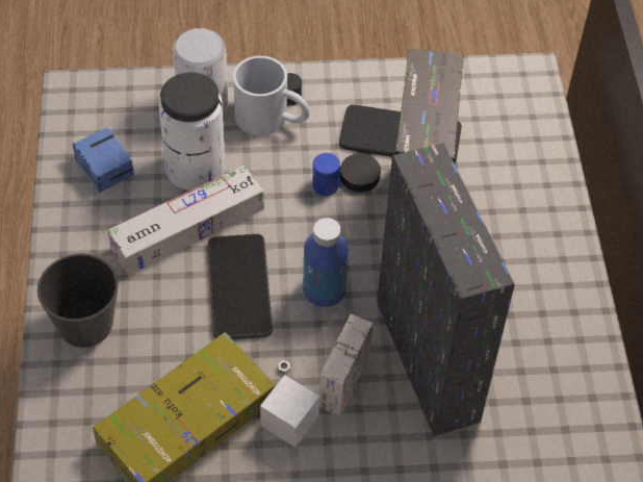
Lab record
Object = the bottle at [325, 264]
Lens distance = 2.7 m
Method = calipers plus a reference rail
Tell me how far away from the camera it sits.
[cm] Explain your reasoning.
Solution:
Depth = 270.0 cm, as given
Answer: 270.0 cm
